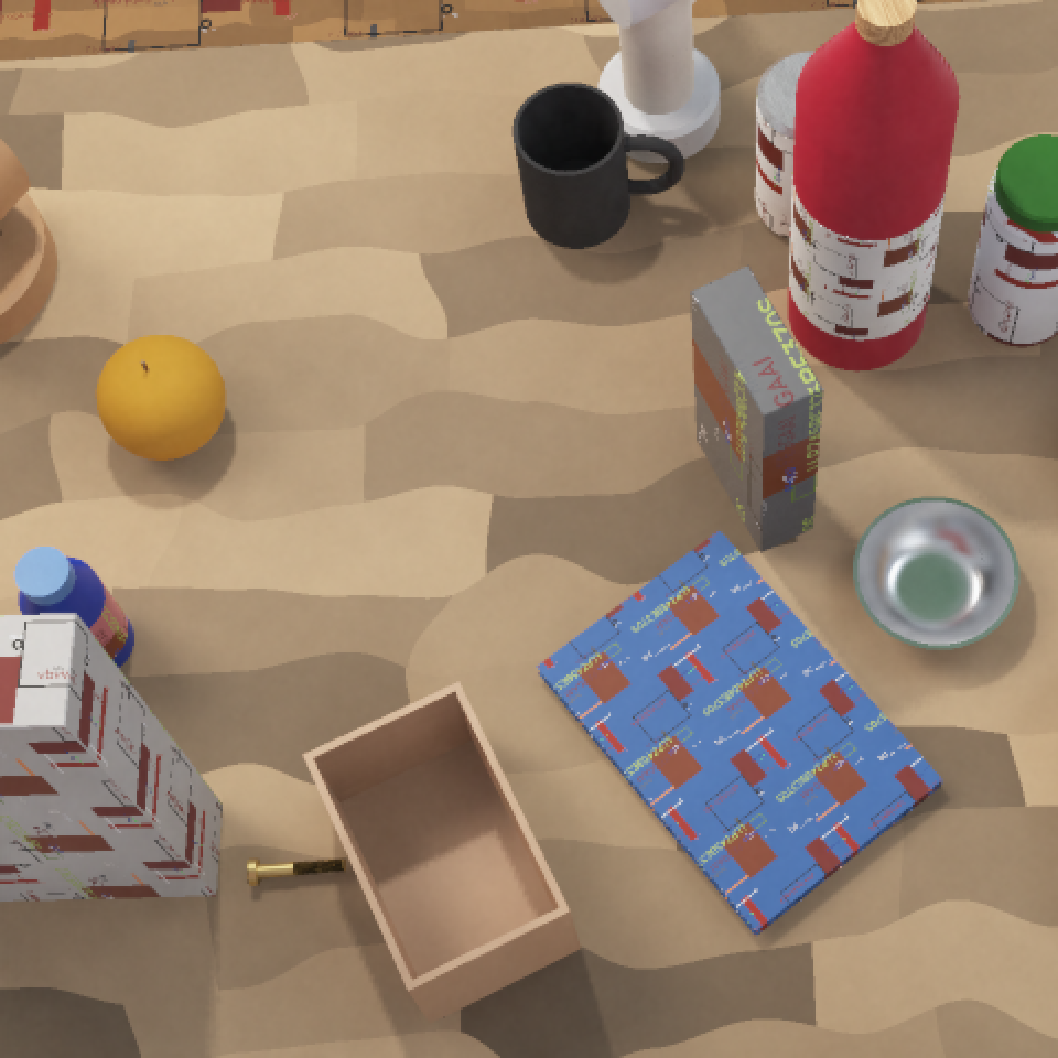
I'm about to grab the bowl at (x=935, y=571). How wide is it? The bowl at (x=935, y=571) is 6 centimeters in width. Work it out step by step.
Real size: about 6.0 cm (from the question)
There's nothing to calculate: the width is 6.0 cm.
